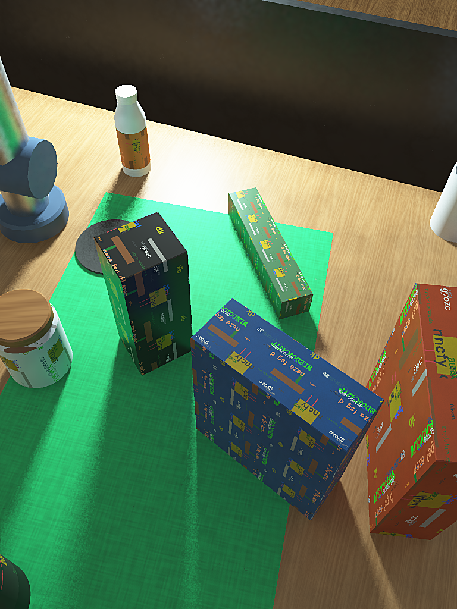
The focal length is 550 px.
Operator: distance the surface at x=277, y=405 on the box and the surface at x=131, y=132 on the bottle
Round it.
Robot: 53 cm
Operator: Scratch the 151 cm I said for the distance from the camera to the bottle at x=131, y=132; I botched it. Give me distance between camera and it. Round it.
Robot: 82 cm
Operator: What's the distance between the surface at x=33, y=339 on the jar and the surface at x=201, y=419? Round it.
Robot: 20 cm
